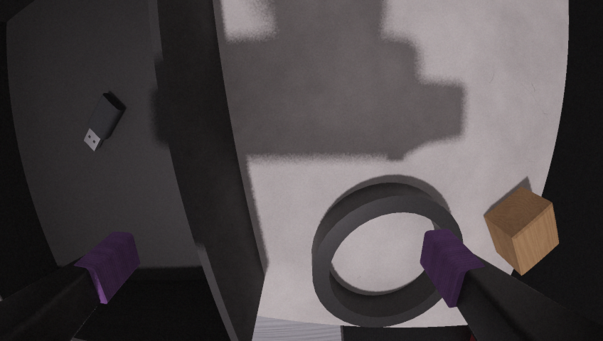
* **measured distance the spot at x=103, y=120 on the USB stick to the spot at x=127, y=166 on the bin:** 3.5 cm
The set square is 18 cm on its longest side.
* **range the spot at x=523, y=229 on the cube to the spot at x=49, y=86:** 33.8 cm
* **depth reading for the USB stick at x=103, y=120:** 15.3 cm
